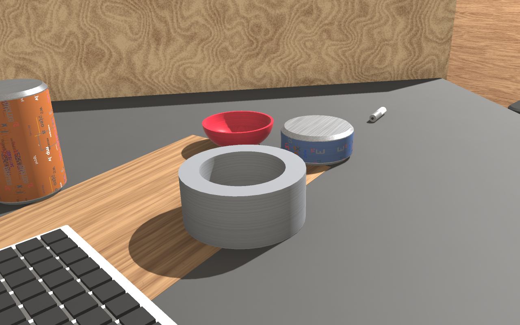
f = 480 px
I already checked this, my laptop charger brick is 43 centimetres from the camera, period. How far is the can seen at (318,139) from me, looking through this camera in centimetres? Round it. 52 centimetres
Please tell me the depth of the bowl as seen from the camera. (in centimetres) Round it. 63 centimetres
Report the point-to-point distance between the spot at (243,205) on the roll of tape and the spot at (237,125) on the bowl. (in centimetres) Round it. 27 centimetres
